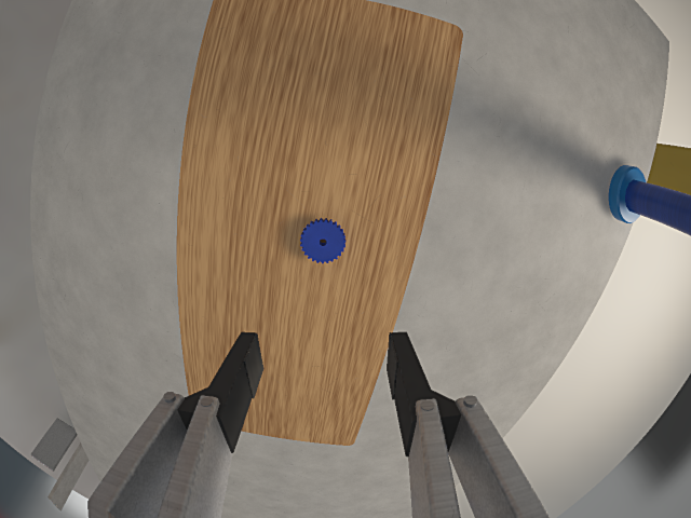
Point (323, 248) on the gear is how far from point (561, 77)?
Approx. 15 in.
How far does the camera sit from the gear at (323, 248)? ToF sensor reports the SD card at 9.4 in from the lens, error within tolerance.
Approx. 13.4 in.
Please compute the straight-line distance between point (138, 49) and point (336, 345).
Approx. 18.2 in.
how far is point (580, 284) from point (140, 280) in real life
Approx. 25.4 in.
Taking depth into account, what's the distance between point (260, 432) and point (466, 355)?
Approx. 14.2 in.
